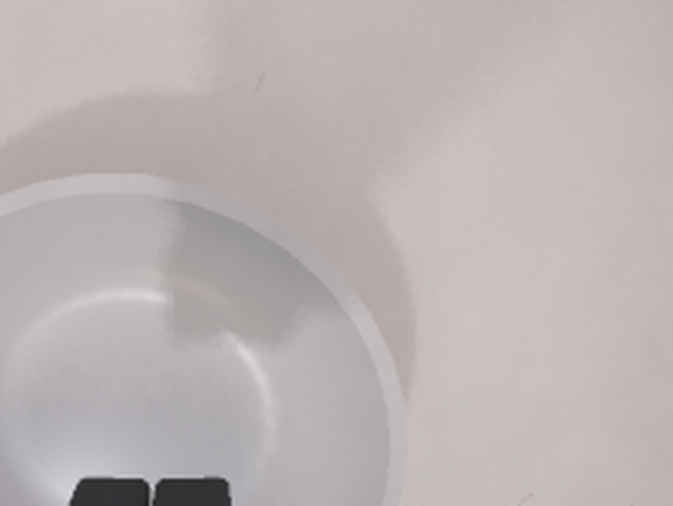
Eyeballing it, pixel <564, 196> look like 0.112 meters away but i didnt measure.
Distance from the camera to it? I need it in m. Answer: Roughly 0.134 meters.
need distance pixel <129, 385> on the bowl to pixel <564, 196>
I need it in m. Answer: Roughly 0.093 meters.
